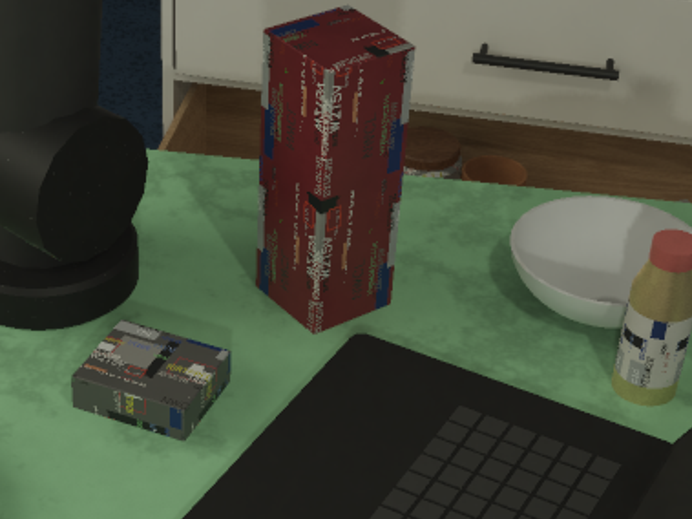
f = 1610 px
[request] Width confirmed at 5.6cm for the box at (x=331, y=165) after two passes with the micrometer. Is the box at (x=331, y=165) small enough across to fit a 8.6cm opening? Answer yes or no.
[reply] yes
